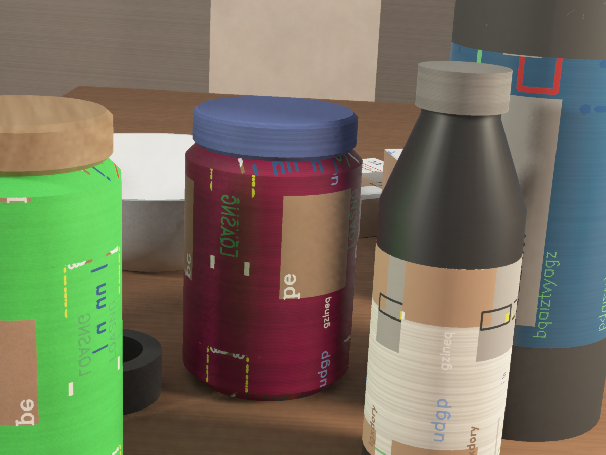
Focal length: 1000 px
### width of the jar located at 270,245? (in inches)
roughly 2.8 inches

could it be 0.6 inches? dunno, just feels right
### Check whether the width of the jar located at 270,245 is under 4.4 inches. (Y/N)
Y

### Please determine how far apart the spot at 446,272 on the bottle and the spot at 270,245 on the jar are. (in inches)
About 3.8 inches apart.

